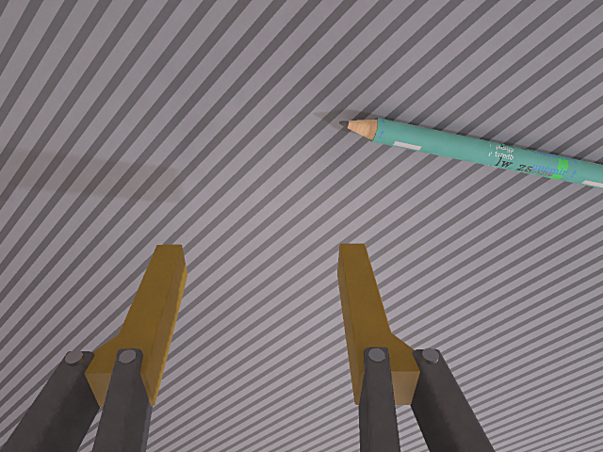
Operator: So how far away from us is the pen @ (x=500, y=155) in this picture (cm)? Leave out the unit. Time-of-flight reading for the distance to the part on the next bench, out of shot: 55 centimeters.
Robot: 18.3
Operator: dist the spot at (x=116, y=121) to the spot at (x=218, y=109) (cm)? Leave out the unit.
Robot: 4.2
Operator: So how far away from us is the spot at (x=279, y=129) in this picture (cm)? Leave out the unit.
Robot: 18.5
